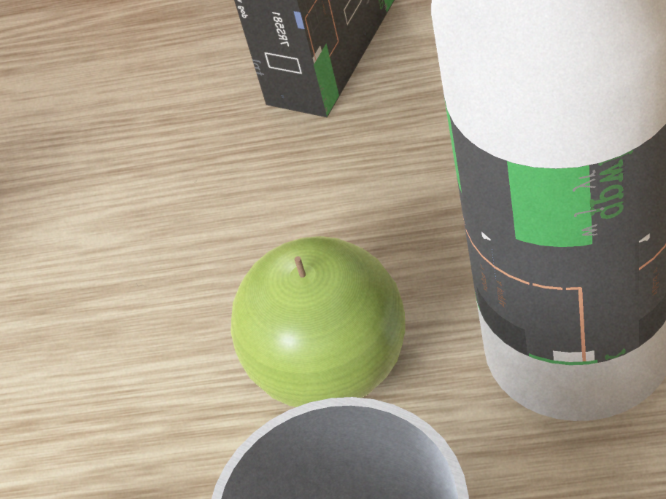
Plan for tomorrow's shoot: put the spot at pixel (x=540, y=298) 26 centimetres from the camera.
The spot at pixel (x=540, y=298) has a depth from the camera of 47 centimetres.
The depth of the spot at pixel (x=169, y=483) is 54 centimetres.
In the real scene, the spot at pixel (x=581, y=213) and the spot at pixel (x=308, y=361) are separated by 13 centimetres, point to point.
